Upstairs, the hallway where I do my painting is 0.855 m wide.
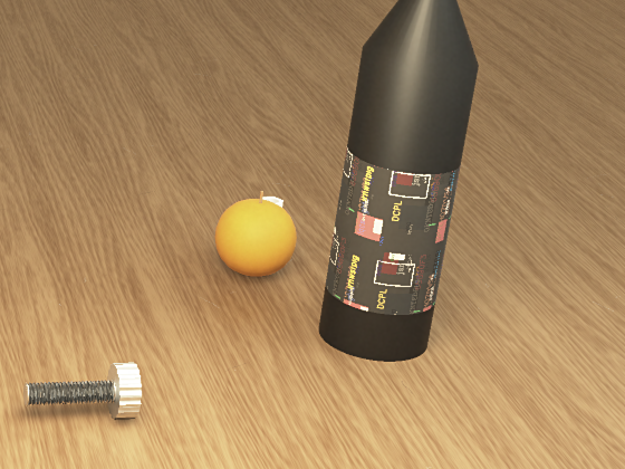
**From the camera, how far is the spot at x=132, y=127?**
1.716 m

